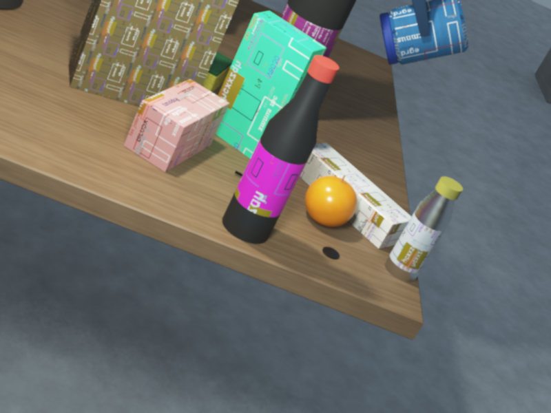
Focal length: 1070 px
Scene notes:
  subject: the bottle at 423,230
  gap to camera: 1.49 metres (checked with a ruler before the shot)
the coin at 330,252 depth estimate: 1.51 metres
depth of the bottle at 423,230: 1.49 metres
